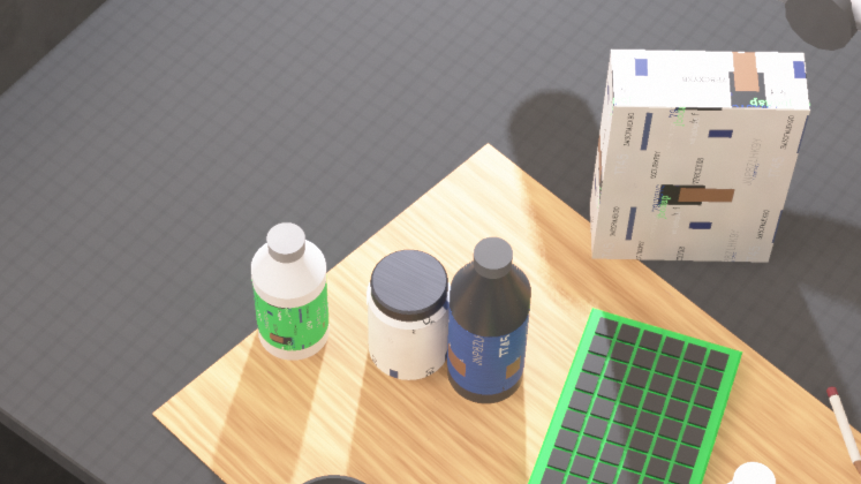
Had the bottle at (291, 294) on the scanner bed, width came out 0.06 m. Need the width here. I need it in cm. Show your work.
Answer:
Actual size ~ 6.0 cm (from the question)
So the width is 6.0 cm.
